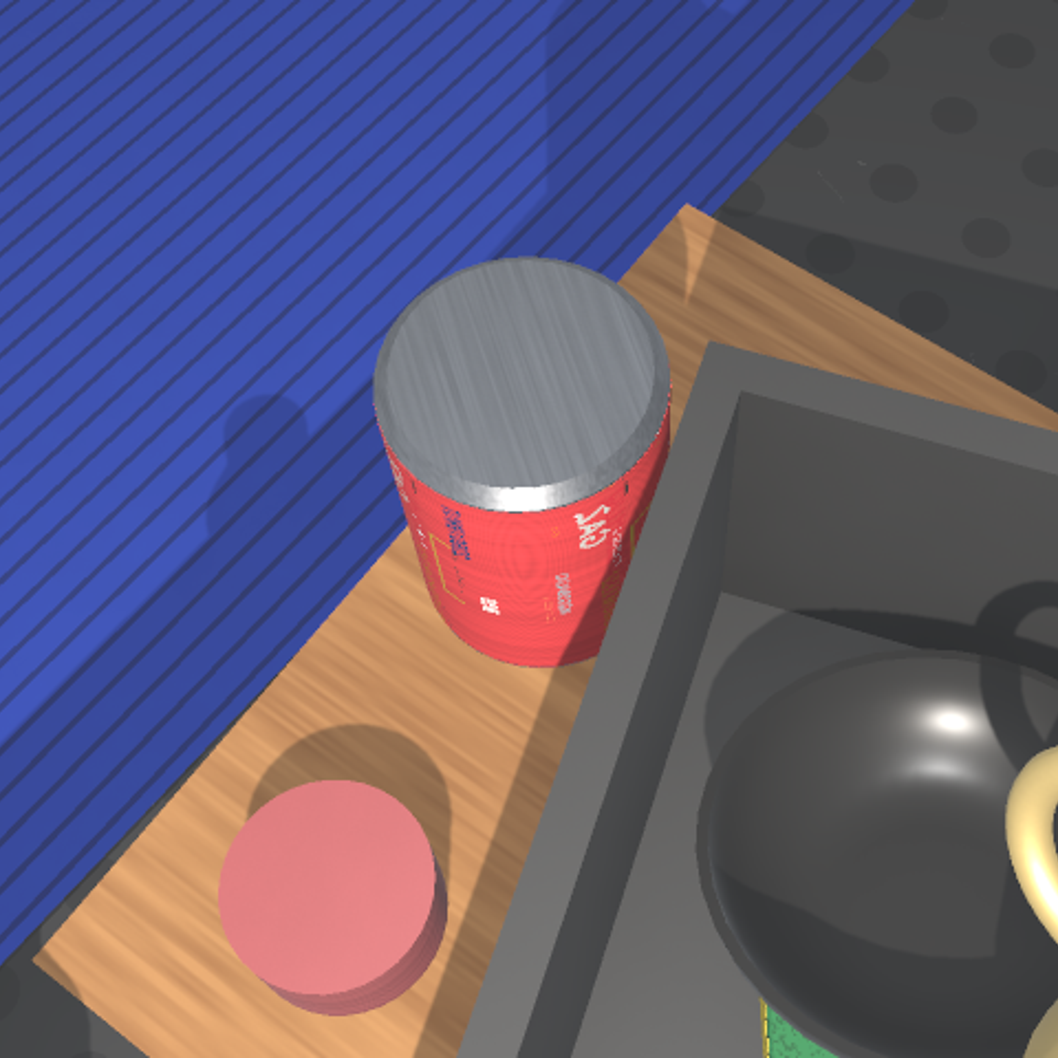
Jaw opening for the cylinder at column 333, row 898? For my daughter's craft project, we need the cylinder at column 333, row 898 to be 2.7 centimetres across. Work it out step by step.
Depth ≈ 43.1 cm
Endpoints: (254, 814), (417, 978)
Size in pixels = √((417 - 254)² + (978 - 814)²) = 231 px
Focal length ≈ 1620 px
Real size = depth × size in pixels / focal length = 43.1 × 231 / 1620 = 6.1 cm
